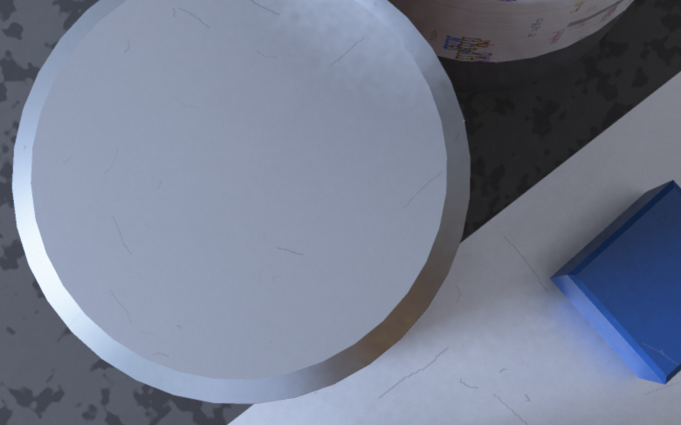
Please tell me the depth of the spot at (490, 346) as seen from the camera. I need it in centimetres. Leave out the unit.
31.4
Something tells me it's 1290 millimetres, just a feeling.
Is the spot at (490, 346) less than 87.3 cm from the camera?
Yep.
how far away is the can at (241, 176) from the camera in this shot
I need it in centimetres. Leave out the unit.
20.8
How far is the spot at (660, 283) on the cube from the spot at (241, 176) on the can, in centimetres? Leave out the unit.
11.5
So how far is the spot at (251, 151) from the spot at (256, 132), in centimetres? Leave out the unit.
0.3
